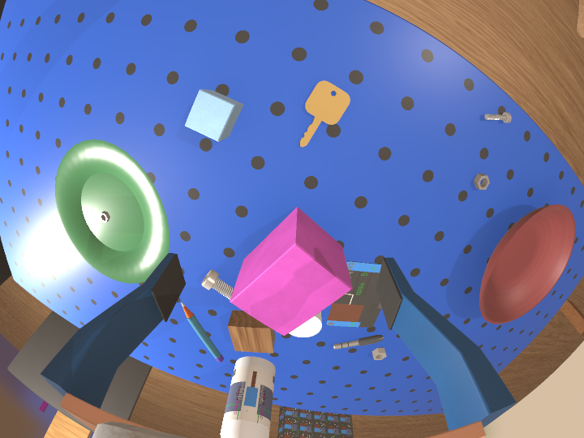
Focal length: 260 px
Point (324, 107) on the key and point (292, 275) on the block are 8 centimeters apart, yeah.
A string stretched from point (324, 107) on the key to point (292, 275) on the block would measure 8 centimeters.
